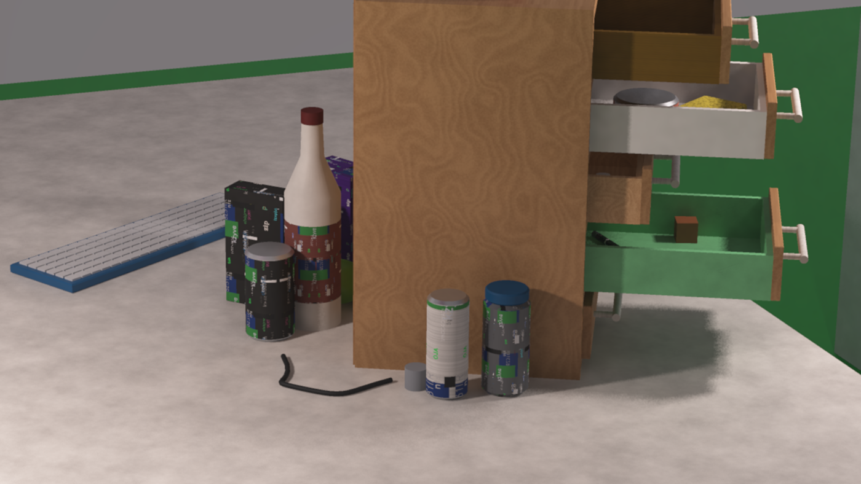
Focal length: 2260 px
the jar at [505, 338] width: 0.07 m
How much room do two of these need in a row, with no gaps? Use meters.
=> Going by the figure you gave, it's 0.14 m.
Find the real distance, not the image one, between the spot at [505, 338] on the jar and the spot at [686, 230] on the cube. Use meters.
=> I get 0.44 m.
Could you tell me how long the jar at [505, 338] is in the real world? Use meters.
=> 0.17 m.
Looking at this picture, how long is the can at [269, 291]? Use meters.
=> It's 0.16 m long.
